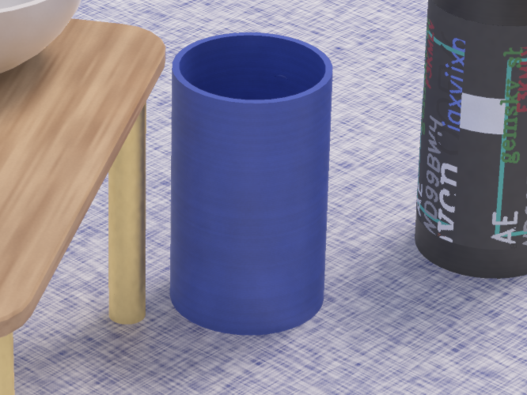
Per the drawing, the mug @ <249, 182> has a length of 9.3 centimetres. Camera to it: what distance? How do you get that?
Actual span ≈ 9.3 cm, as given
Edge pixels: (249, 334), (252, 32)
Span in pixels = √((252 - 249)² + (334 - 32)²) = 302 px
Focal length ≈ 2610 px
Distance from the camera = focal length × actual span / span in pixels = 2610 × 9.3 / 302 = 80.4 cm
